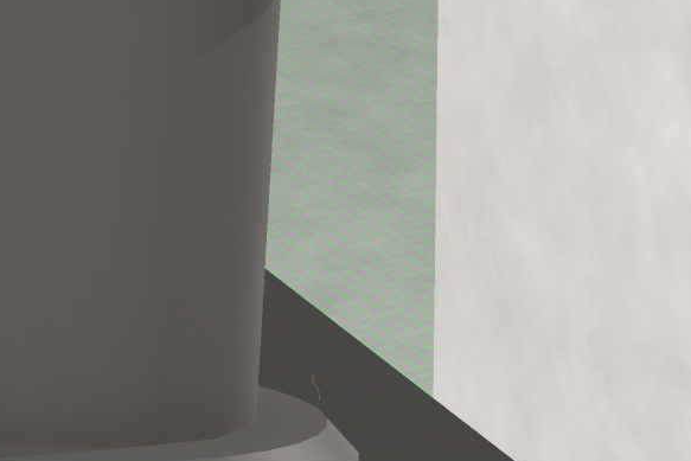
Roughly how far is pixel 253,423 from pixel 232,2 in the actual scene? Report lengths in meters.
about 0.038m
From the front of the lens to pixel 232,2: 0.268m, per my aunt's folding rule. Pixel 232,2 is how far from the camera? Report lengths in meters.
0.268m
